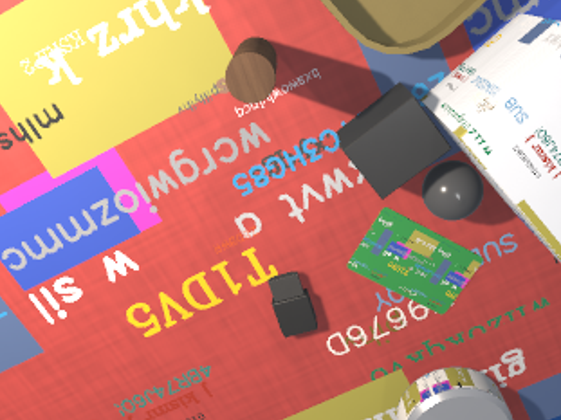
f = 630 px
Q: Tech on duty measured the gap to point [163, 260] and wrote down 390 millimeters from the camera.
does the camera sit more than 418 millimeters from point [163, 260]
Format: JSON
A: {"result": false}
